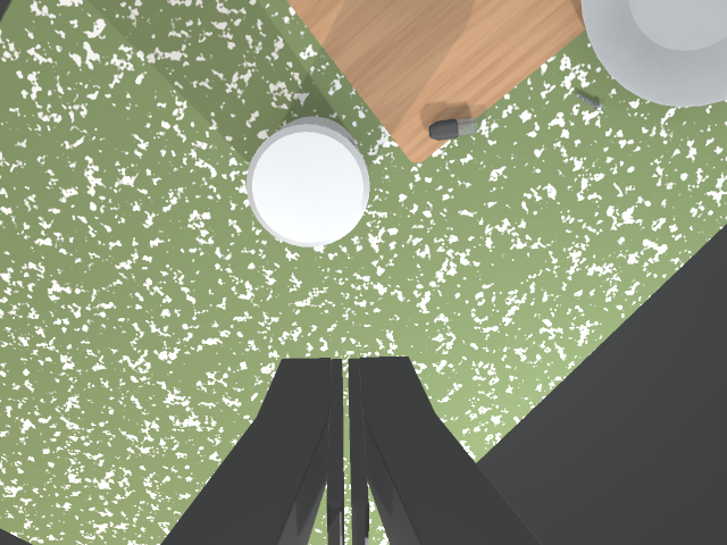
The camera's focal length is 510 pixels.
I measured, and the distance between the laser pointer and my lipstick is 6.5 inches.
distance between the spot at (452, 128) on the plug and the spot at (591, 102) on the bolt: 4.3 inches
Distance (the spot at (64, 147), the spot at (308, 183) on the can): 8.8 inches
